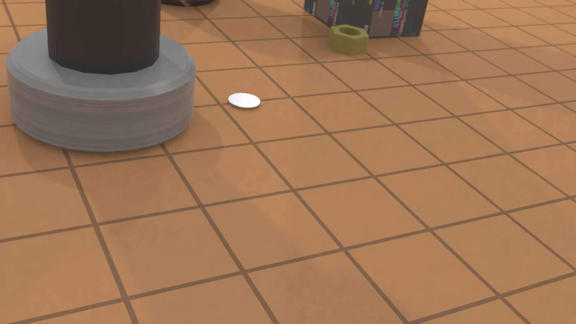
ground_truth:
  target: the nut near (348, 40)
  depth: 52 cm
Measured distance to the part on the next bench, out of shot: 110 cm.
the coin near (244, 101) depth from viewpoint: 42 cm
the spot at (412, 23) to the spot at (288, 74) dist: 16 cm
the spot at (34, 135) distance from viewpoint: 35 cm
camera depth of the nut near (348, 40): 52 cm
